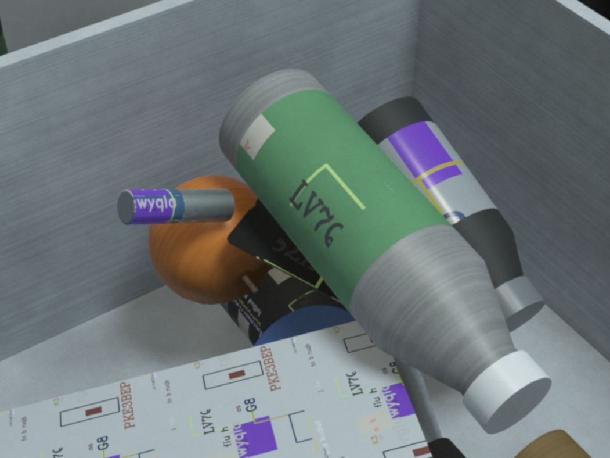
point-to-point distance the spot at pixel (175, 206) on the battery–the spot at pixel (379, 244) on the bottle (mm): 90
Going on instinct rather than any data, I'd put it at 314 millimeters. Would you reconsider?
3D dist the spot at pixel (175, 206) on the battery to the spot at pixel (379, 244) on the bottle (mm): 90
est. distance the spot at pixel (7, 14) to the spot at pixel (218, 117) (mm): 317
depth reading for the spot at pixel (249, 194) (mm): 474
